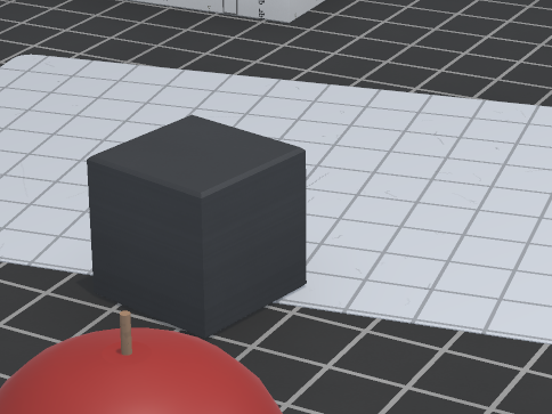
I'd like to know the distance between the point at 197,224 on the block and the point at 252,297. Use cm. It comes to 4.1 cm.
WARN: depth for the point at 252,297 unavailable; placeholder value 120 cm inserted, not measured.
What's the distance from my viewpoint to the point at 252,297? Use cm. I'd estimate 58.3 cm.
